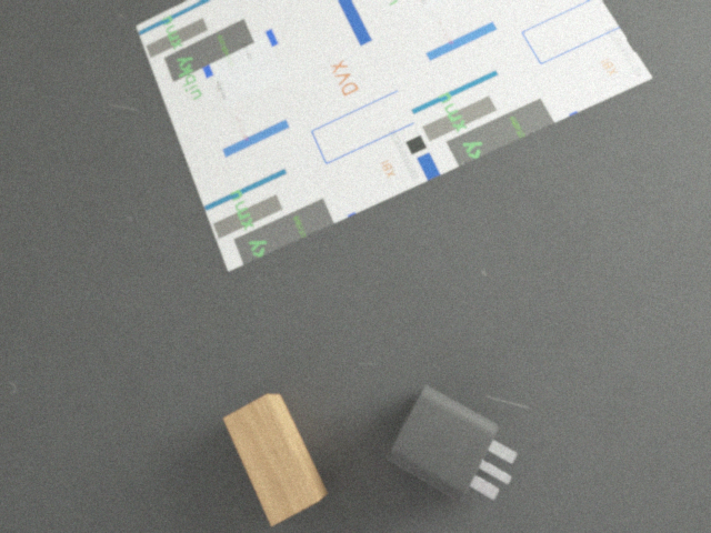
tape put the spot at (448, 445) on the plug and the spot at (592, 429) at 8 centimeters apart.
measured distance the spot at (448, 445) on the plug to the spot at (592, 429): 8 centimeters
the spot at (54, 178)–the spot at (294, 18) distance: 18 centimeters
